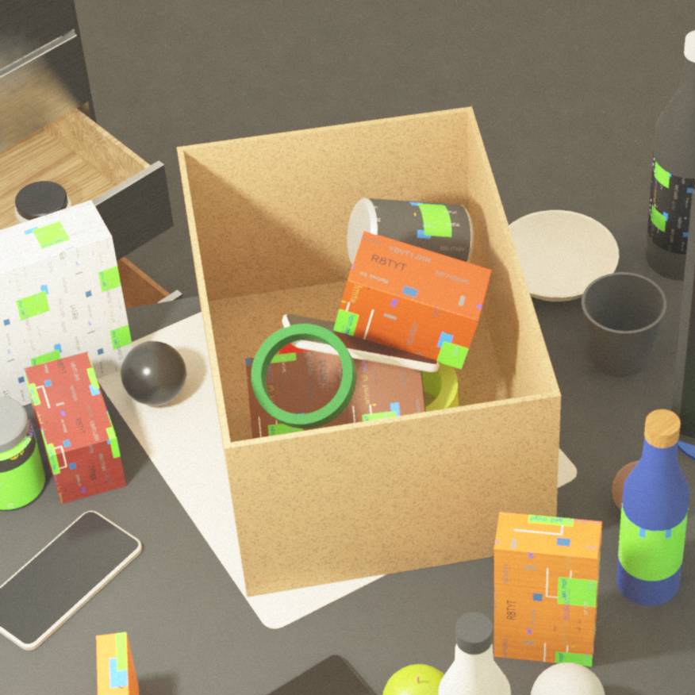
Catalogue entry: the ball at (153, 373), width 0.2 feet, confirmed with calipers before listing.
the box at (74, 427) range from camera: 6.2 feet
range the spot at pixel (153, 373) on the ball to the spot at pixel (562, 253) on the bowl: 1.5 feet
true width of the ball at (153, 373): 0.2 feet
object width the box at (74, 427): 0.2 feet
